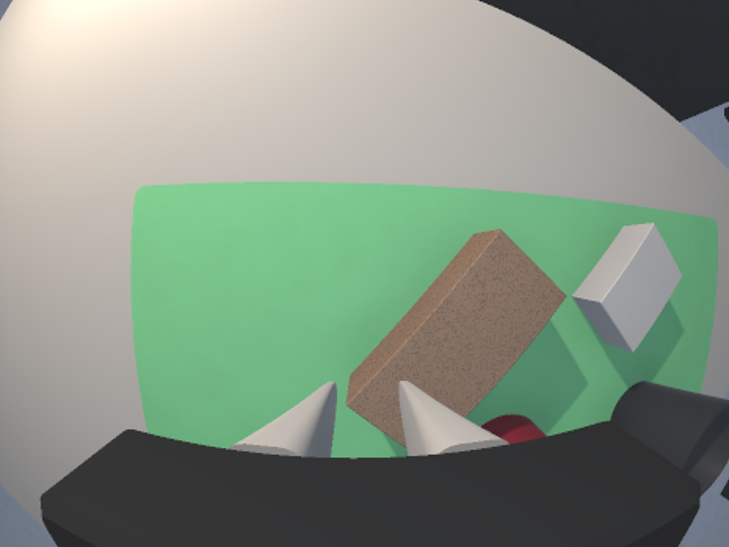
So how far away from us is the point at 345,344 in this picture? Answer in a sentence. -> Its depth is about 233 mm.
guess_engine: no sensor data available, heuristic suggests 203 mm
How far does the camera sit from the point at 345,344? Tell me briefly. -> Somewhere near 233 mm.
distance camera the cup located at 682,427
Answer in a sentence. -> The cup located at 682,427 sits about 147 mm away.
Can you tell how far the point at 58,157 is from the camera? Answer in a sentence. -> Its depth is about 228 mm.
